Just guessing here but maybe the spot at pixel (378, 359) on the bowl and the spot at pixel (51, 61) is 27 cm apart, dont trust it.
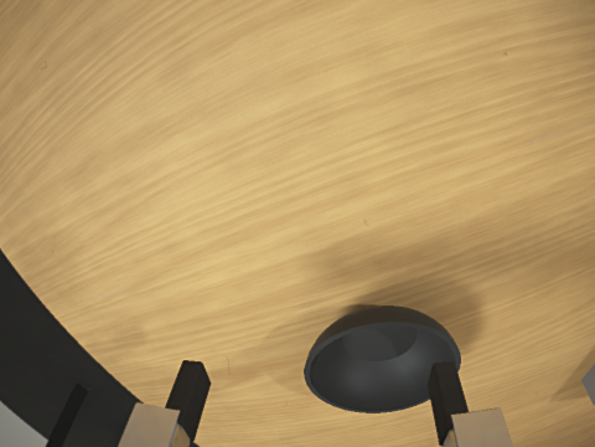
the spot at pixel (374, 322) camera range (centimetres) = 16.4
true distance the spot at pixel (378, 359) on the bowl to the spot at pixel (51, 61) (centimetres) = 25.6
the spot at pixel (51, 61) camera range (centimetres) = 14.2
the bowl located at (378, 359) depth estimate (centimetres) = 21.8
